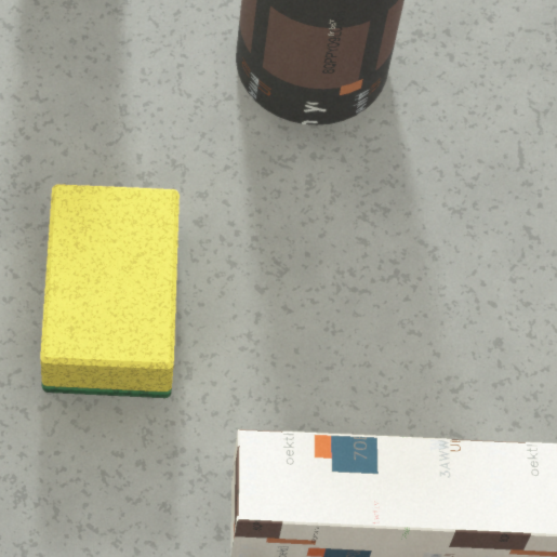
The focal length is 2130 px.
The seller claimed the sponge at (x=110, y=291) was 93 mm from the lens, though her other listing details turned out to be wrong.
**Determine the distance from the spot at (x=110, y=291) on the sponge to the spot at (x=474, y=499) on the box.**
172 mm

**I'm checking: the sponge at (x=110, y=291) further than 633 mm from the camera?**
yes

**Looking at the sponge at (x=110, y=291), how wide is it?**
55 mm

